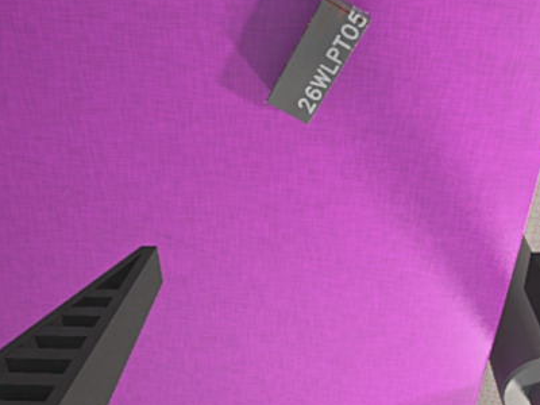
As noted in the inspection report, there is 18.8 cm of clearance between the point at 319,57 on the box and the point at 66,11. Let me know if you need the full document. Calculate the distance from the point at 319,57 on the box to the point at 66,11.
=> 18.8 cm
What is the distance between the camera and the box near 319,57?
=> 36.9 cm
